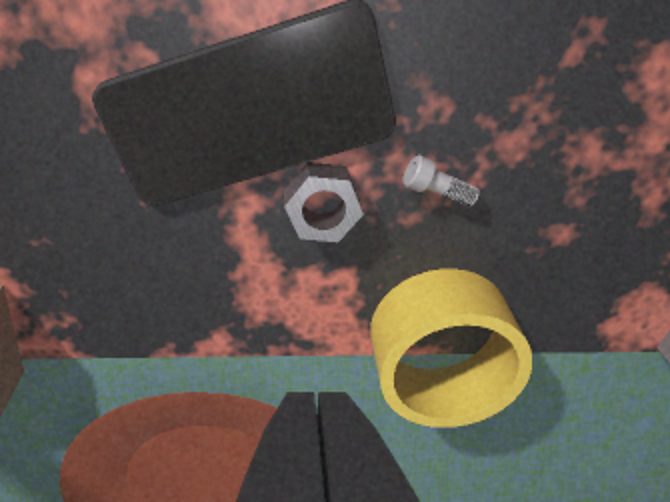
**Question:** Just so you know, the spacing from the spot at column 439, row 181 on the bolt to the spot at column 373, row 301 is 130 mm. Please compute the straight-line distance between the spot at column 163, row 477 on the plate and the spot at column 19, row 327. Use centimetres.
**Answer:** 22.9

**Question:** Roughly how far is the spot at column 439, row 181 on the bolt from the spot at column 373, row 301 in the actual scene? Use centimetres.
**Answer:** 13

